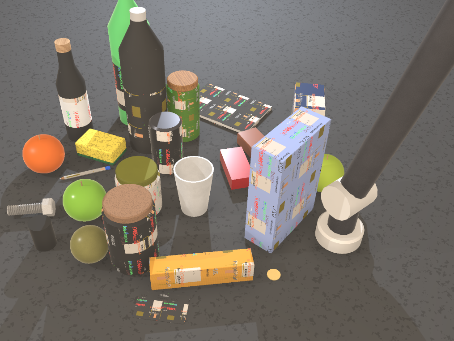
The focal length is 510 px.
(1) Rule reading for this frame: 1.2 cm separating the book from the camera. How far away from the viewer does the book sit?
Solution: 1.2 cm can't be right. It looks like about 1.244 metres.
